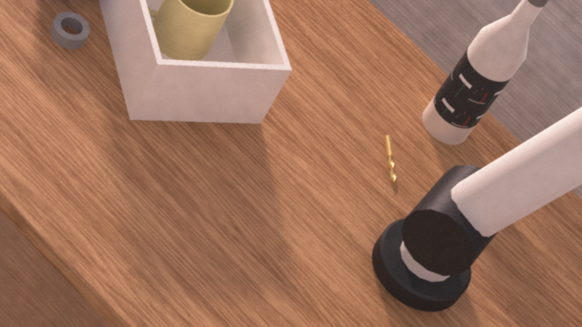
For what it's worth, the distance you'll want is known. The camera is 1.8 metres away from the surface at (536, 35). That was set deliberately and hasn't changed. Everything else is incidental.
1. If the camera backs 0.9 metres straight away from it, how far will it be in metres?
2.7 metres.
